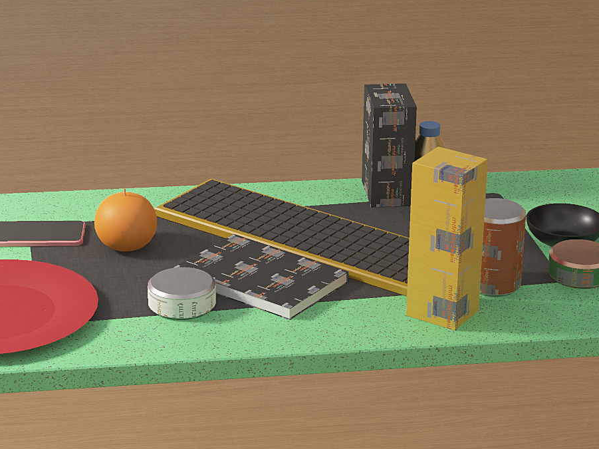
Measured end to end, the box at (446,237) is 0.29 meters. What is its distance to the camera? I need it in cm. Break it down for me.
True size = 29.0 cm (as stated)
Opposite edges: (440, 325), (450, 150)
Apparent size = √((450 - 440)² + (325 - 150)²) = 175 px
Focal length ≈ 1730 px
Distance from the camera = focal length × true size / apparent size = 1730 × 29.0 / 175 = 286.7 cm
